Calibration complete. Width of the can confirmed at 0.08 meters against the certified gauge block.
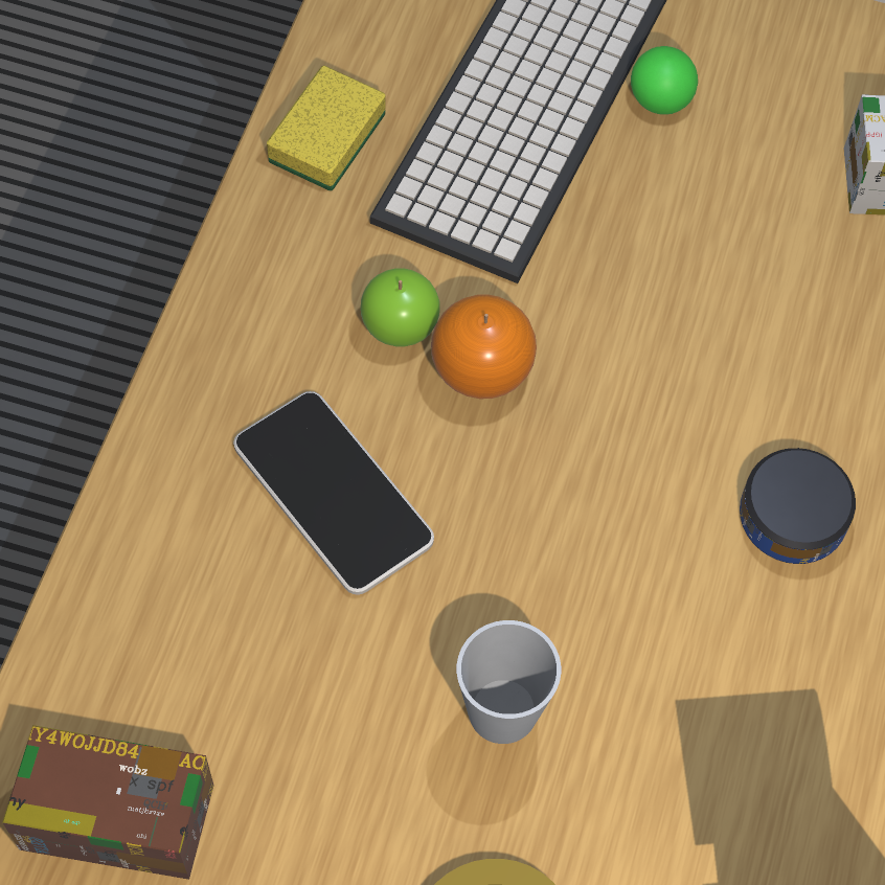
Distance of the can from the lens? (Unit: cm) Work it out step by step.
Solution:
Real size ≈ 8.0 cm (given)
Opposite edges: (746, 480), (847, 530)
Size in the image = √((847 - 746)² + (530 - 480)²) = 113 px
Focal length ≈ 1960 px
Depth = focal length · real size / size in the image = 1960 · 8.0 / 113 = 138.8 cm
